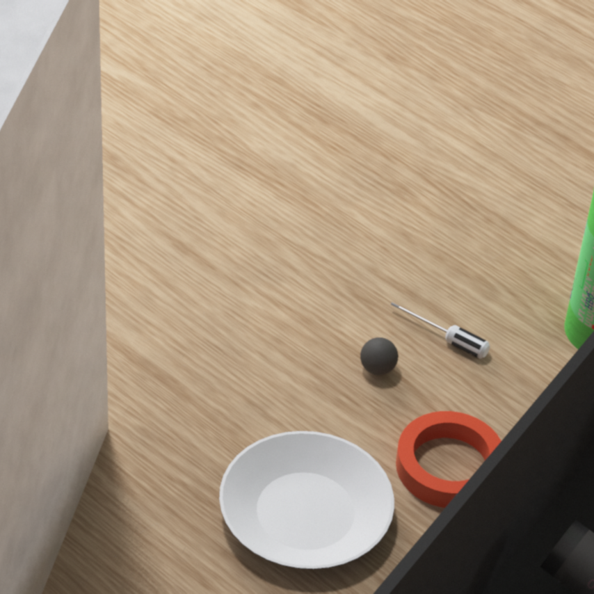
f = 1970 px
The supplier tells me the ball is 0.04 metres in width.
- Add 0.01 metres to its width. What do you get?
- 0.05 metres
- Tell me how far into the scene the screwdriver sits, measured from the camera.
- About 2.15 metres
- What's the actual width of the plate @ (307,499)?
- About 0.17 metres
